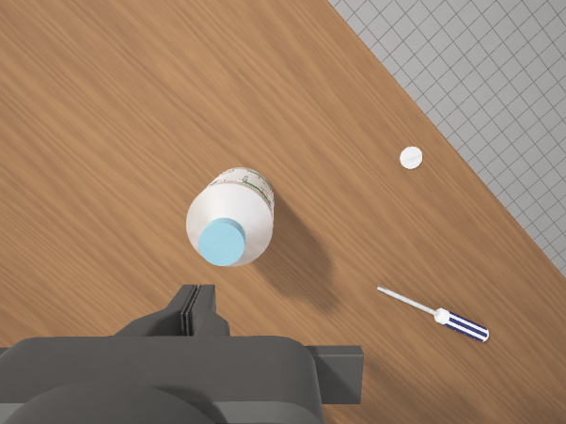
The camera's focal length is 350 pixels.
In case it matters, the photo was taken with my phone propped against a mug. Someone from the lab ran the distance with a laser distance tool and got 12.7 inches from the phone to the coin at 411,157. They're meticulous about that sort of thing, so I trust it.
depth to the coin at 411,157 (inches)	12.7
